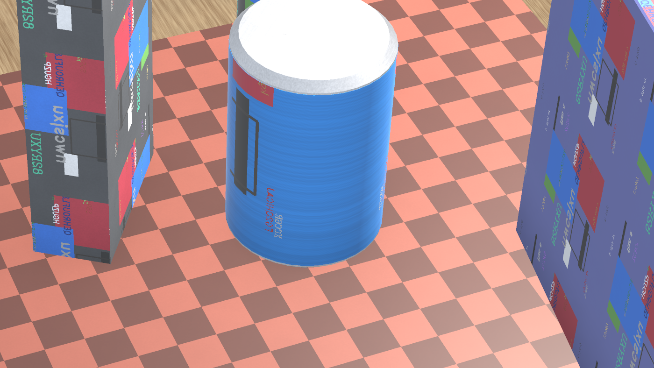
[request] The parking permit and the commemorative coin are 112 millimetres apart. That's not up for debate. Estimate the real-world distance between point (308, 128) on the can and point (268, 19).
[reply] 55 millimetres
